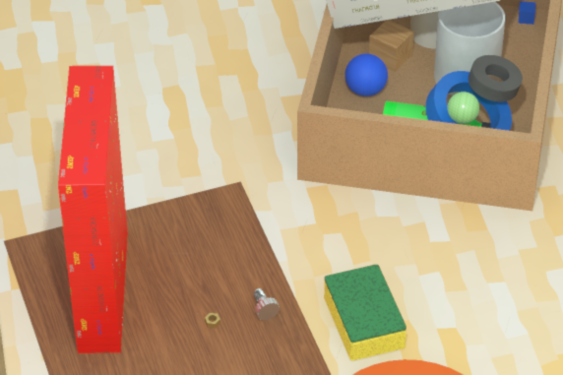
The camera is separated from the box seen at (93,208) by 2.2 meters.
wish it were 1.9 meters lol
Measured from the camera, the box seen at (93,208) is 2.2 meters away.
